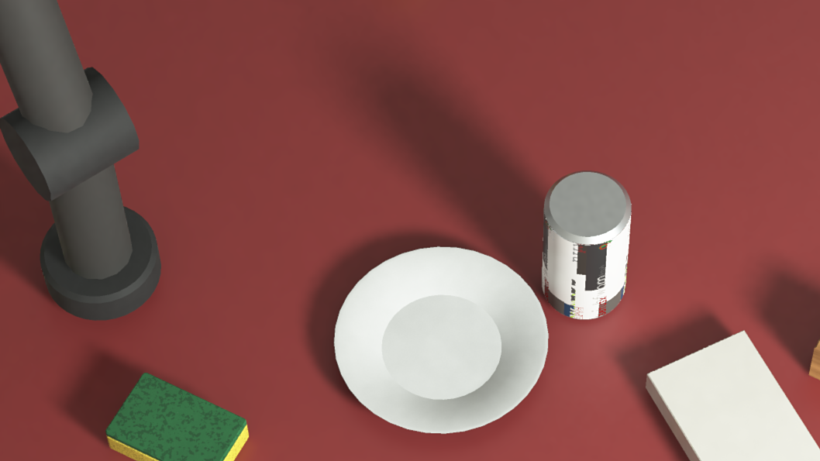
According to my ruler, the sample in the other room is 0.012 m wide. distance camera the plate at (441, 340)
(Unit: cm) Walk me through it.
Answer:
Real span ≈ 16.6 cm
Opposite edges: (334, 340), (547, 340)
Apparent span = 547 - 334 = 213 px
Focal length ≈ 2740 px
Distance = focal length × real span / apparent span = 2740 × 16.6 / 213 = 213.5 cm
